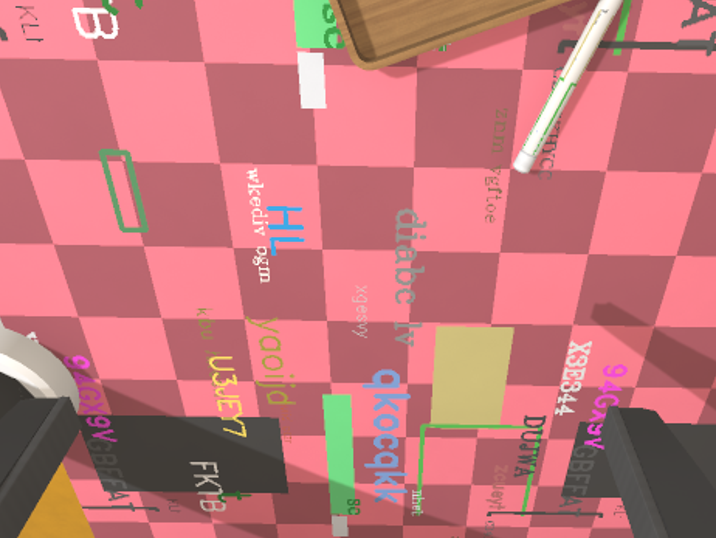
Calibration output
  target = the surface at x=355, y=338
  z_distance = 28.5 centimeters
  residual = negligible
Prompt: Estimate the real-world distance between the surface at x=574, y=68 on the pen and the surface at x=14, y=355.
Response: 27.1 centimeters

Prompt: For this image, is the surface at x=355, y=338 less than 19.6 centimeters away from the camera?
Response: no

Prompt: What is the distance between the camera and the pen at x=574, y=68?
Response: 20.6 centimeters

